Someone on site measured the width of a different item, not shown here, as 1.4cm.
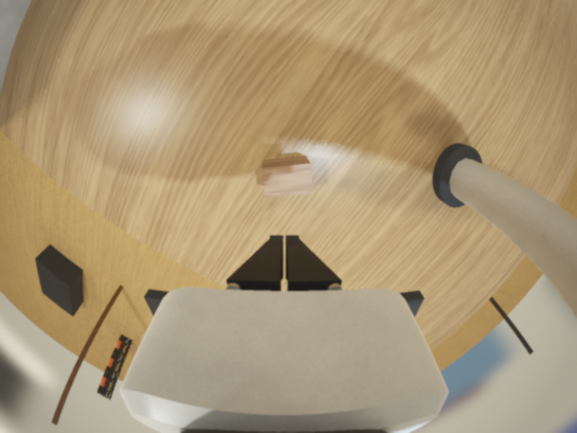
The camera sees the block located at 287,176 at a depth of 21.9cm.
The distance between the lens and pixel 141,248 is 129.7cm.
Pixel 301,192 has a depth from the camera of 22.7cm.
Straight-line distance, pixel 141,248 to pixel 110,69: 140.4cm.
